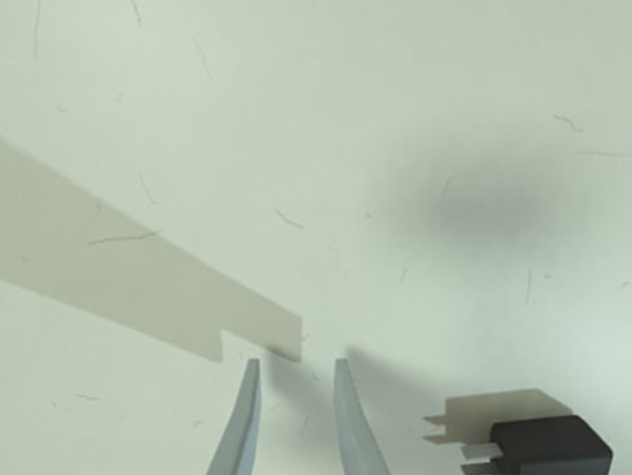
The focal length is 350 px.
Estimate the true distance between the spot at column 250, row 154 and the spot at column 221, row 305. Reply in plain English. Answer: The straight-line distance between the spot at column 250, row 154 and the spot at column 221, row 305 is 62 mm.
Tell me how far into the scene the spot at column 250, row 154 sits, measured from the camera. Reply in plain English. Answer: Relative to the camera, the spot at column 250, row 154 sits at a depth of 121 mm.
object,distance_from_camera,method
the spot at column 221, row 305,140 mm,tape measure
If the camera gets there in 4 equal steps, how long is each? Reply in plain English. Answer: That comes to 35 mm.
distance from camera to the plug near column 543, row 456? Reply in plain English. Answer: The plug near column 543, row 456 has a depth from the camera of 149 mm.
